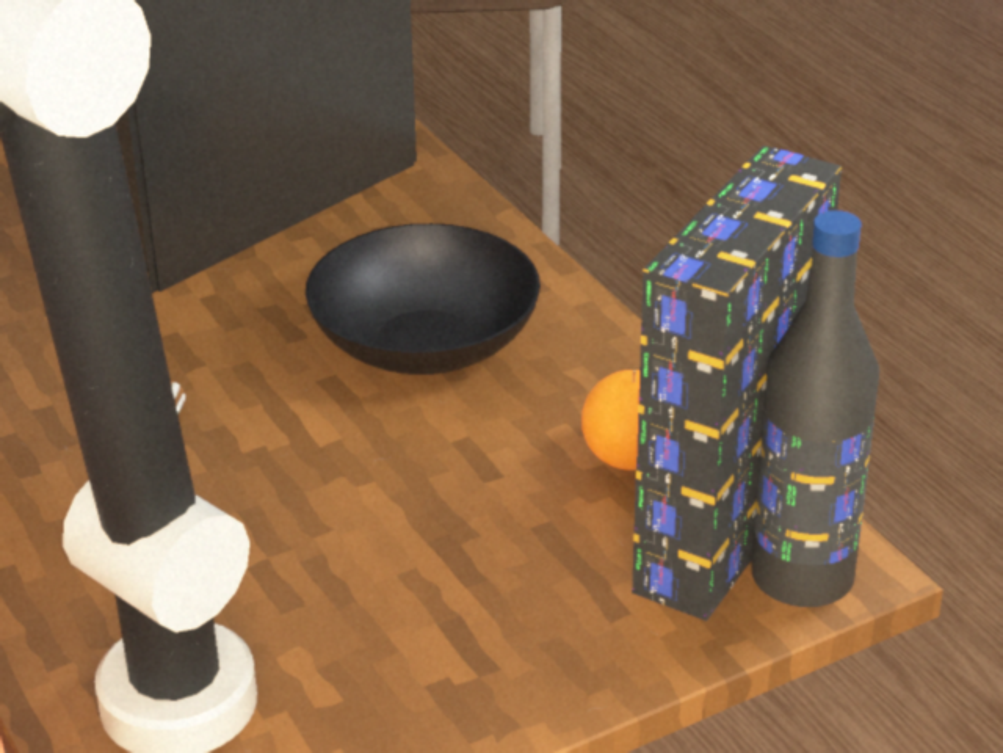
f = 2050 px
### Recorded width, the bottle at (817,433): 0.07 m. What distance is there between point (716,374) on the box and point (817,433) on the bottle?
Around 0.09 m

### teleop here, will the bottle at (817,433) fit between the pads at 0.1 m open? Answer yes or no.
Yes

